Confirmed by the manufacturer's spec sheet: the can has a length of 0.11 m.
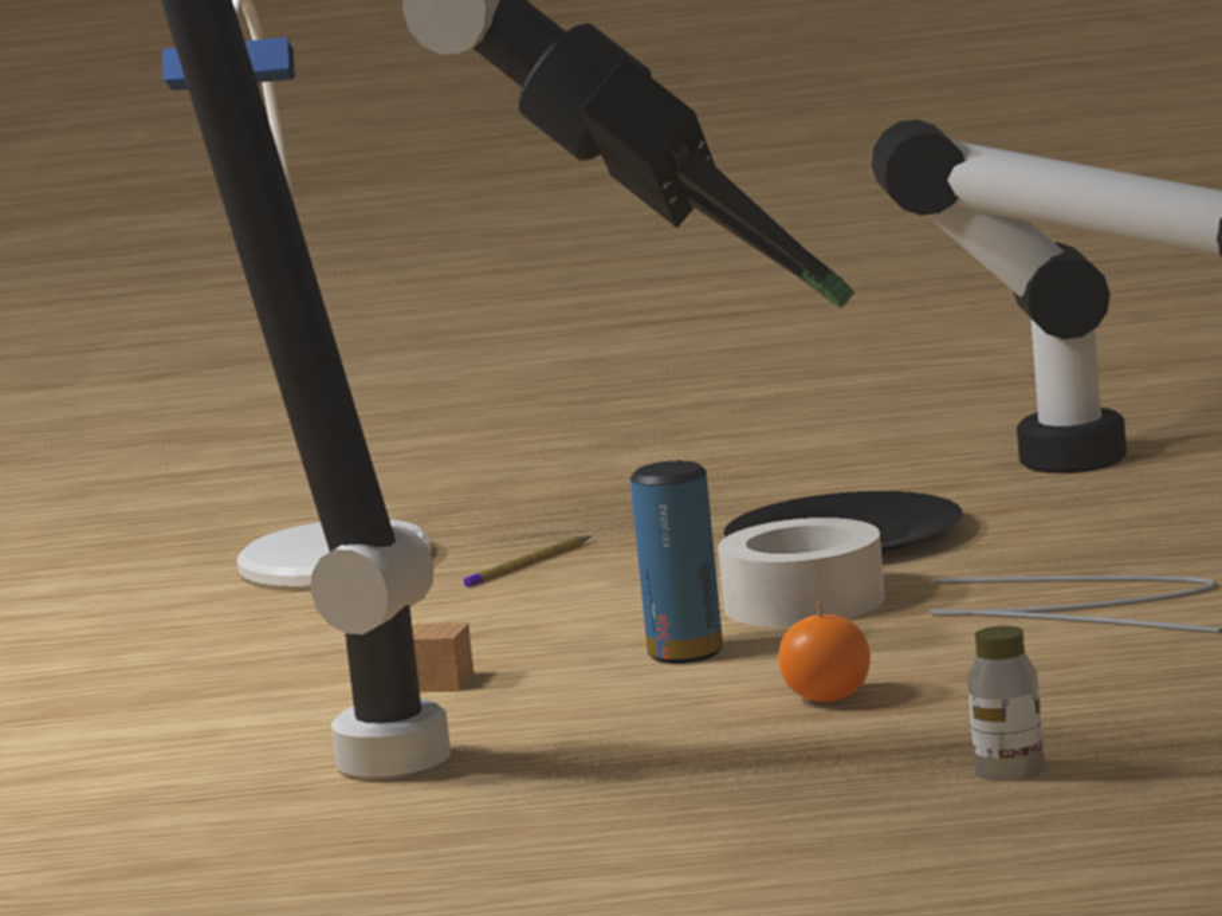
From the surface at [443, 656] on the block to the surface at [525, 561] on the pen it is 0.25 m.
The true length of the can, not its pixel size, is 0.11 m.
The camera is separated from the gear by 2.07 m.
